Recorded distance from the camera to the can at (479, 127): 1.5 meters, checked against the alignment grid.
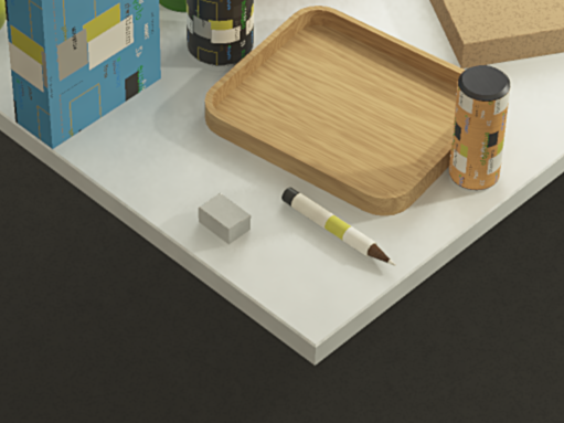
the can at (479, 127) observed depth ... 1.5 meters
